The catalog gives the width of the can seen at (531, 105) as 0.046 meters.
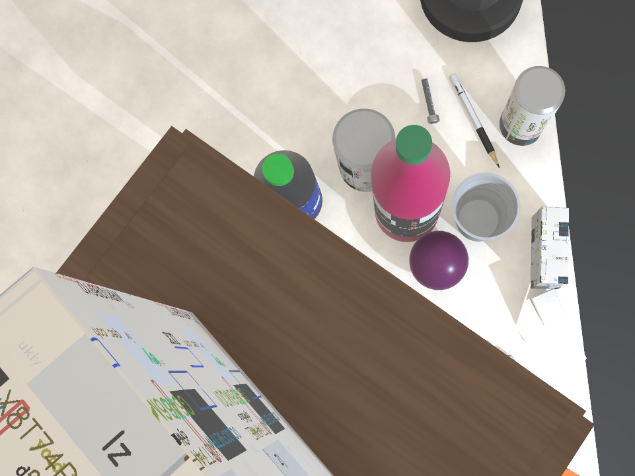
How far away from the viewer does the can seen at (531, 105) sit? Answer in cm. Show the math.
Real span ≈ 4.6 cm (from the question)
Edges: (509, 95), (553, 116)
Span in the image = sqrt((553 - 509)^2 + (116 - 95)^2) = 49 px
Focal length ≈ 850 px
Depth = focal length * real span / span in the image = 850 * 4.6 / 49 = 79.8 cm
